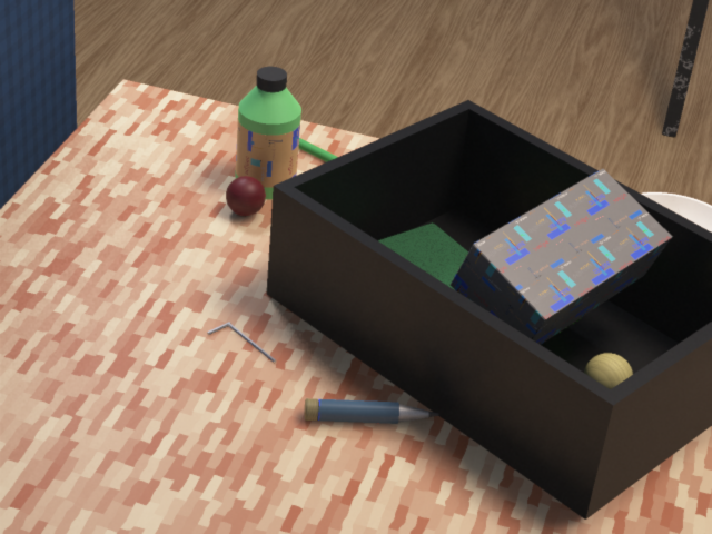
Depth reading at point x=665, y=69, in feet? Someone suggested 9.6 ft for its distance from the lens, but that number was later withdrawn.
11.8
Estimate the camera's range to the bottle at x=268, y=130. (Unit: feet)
4.9
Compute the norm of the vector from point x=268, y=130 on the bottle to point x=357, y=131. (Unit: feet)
5.8
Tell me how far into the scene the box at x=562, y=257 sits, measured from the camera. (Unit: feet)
4.2
